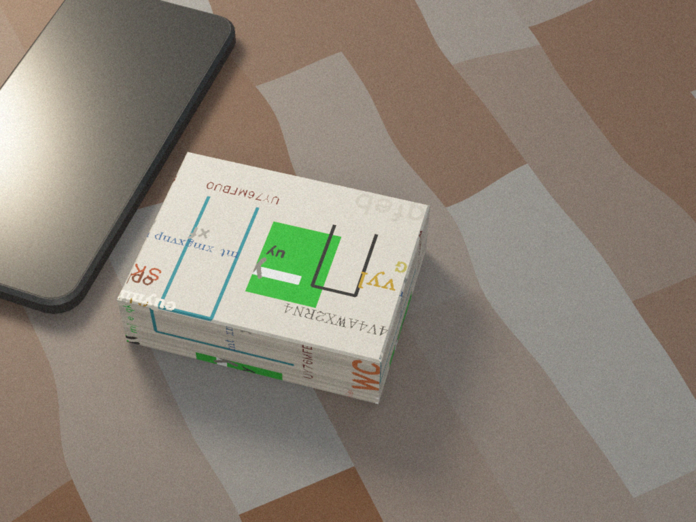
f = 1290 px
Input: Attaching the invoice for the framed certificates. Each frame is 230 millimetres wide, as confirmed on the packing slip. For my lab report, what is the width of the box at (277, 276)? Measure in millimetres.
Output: 90
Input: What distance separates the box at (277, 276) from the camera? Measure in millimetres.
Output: 422
